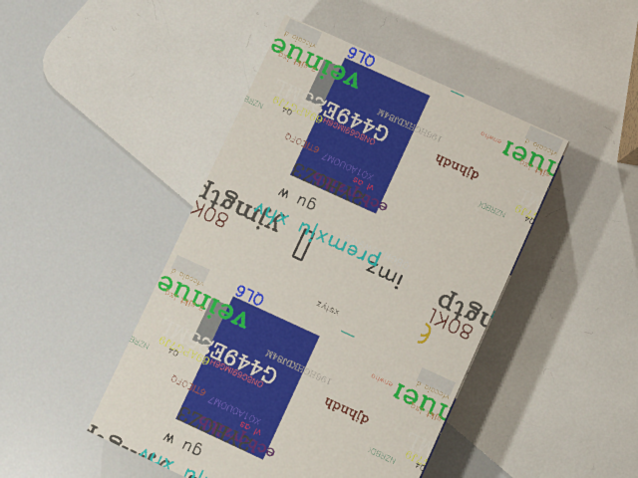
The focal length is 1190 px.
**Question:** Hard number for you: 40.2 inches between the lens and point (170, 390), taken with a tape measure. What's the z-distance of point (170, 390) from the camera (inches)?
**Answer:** 40.2

